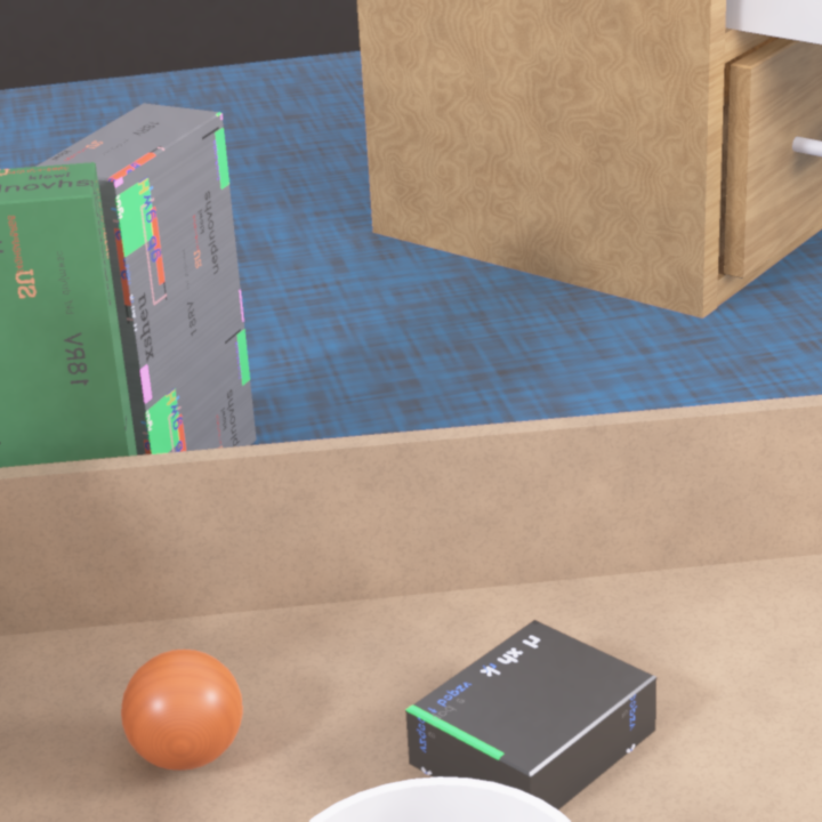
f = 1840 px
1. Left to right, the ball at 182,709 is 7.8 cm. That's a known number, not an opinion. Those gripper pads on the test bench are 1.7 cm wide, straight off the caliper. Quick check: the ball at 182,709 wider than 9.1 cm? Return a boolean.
false
